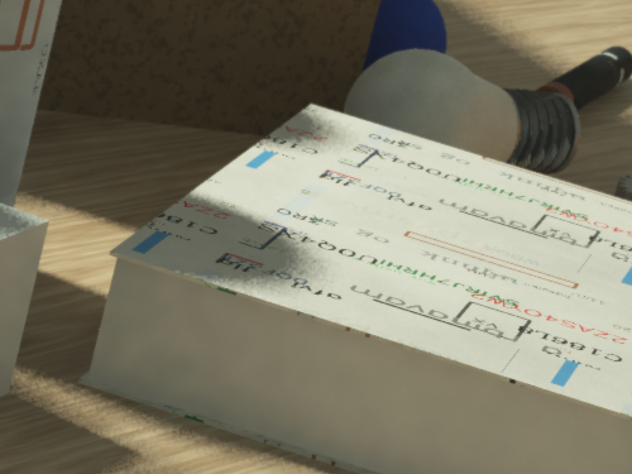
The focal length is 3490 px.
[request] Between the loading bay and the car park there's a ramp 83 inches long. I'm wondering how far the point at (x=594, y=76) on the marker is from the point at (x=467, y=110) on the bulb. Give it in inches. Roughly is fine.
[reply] around 8 inches
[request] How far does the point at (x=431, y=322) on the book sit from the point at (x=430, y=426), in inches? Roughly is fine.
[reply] around 1 inch
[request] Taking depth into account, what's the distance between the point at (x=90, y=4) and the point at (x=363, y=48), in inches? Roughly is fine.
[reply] around 4 inches
